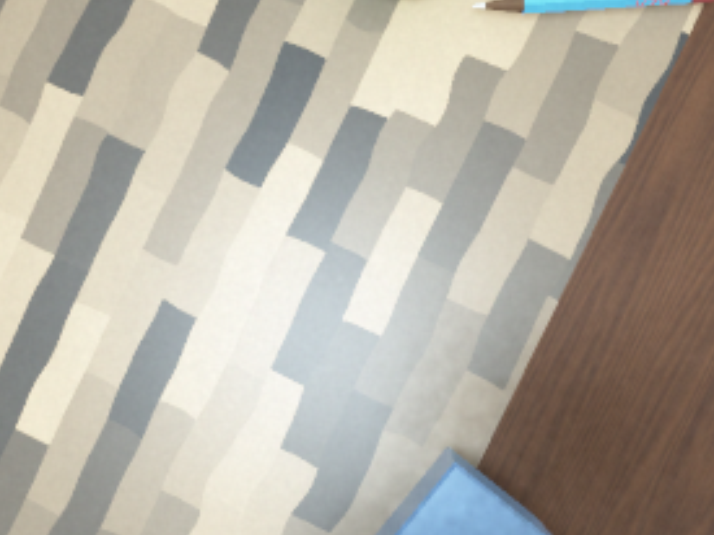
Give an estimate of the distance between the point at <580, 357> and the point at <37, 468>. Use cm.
About 22.9cm
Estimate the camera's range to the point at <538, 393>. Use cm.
About 35.7cm
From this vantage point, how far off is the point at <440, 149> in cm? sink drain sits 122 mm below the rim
About 37.1cm
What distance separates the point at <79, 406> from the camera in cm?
About 36.8cm
